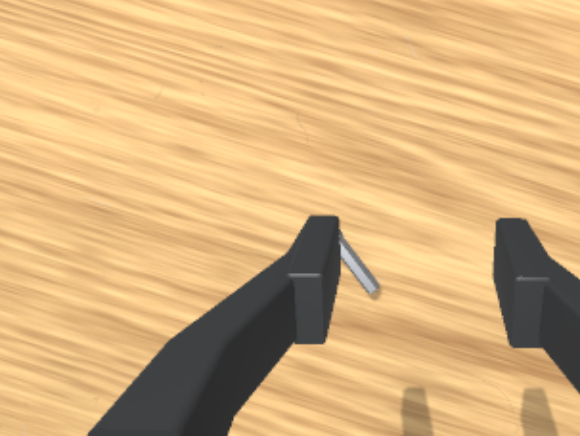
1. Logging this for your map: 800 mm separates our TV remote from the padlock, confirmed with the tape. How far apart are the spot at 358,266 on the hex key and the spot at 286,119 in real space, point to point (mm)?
It's about 83 millimetres.
